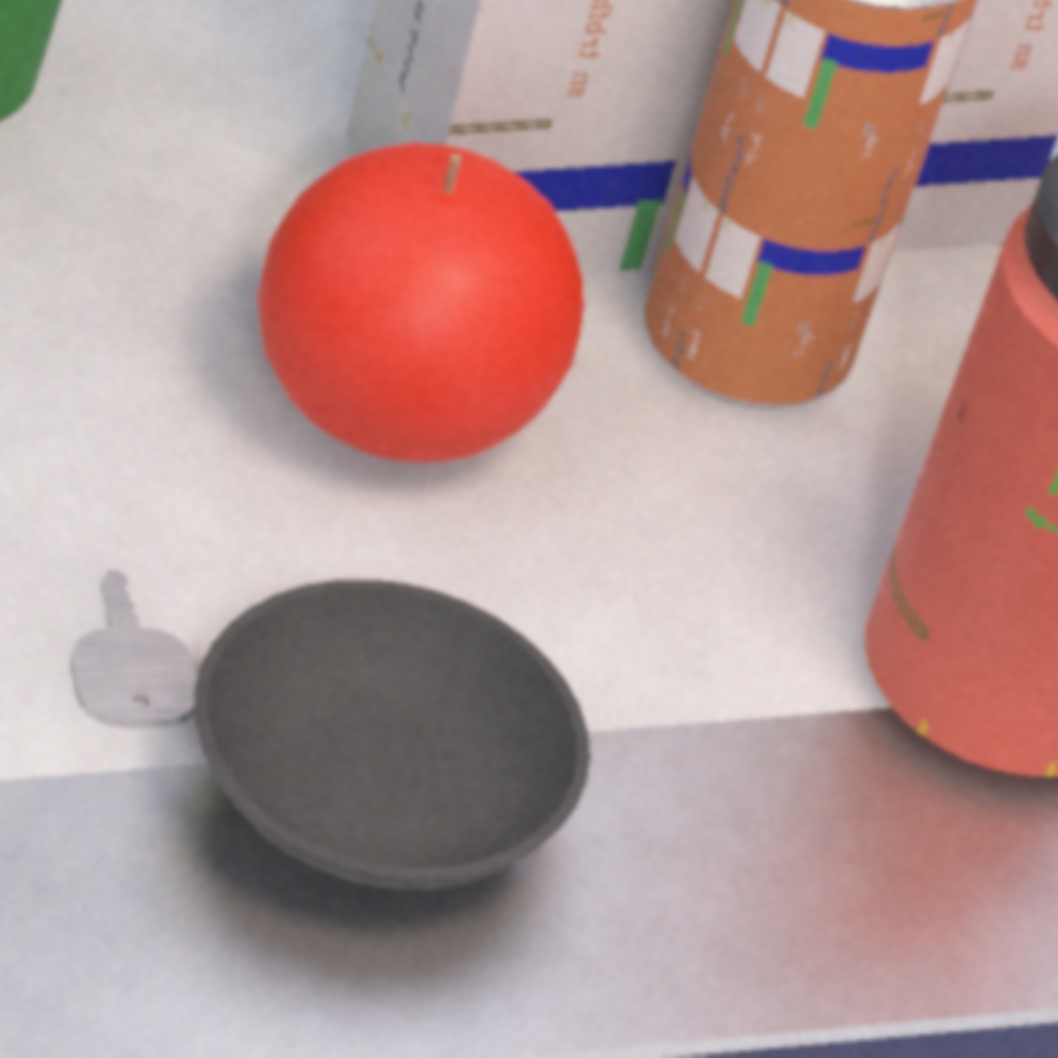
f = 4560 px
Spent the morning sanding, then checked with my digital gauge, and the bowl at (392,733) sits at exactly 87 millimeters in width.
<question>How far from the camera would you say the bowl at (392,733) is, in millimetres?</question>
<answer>Depth: 1025 millimeters.</answer>
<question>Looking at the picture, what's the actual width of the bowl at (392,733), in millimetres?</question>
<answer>87 millimeters wide.</answer>
